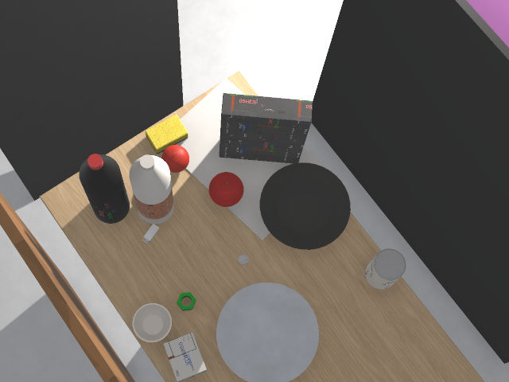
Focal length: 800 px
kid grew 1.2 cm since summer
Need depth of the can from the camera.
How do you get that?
Physical size ≈ 6.9 cm
Edges: (374, 258), (396, 280)
Apparent size = √((396 − 374)² + (280 − 258)²) = 31 px
Distance from the camera = focal length × physical size ÷ apparent size = 800 × 6.9 ÷ 31 = 178.1 cm
